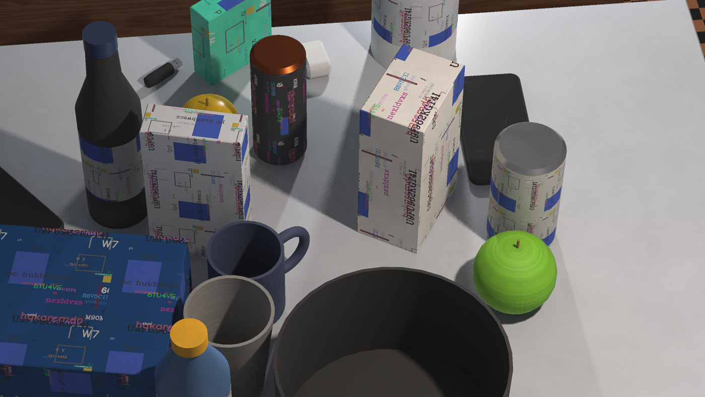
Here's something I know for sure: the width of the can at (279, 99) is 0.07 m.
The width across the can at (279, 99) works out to 0.07 m.
